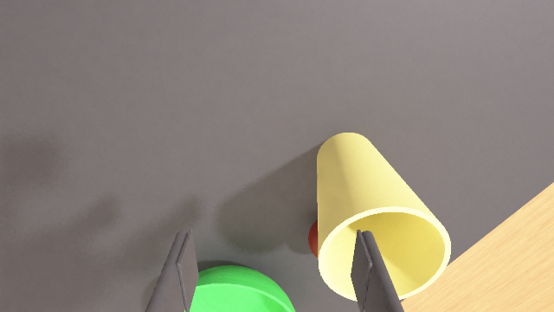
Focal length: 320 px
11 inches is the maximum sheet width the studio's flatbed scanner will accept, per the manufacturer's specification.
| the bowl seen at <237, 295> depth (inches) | 13 |
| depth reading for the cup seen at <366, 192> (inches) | 7 |
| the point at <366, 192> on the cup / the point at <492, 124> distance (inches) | 6 |
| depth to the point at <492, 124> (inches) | 10 |
